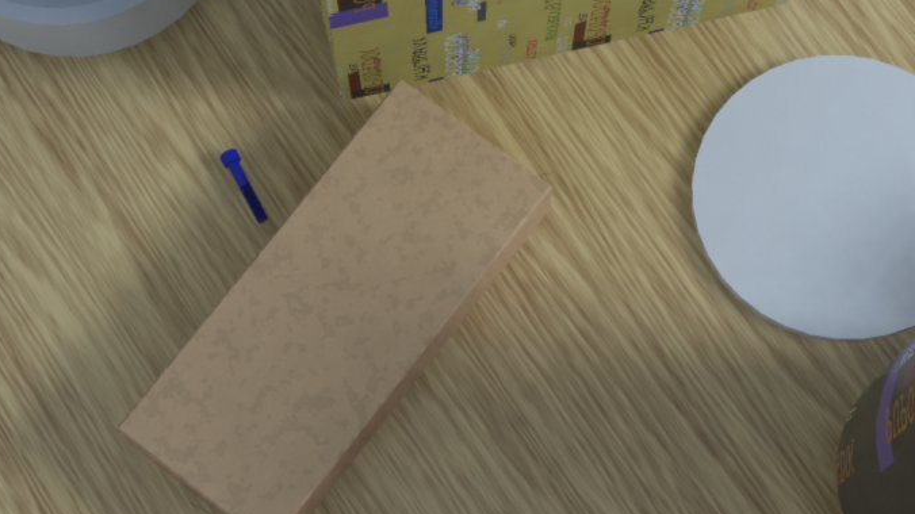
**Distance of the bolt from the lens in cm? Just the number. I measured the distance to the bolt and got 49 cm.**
49

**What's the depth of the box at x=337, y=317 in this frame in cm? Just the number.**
46.3

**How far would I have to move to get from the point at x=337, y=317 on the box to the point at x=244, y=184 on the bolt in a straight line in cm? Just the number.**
4.9

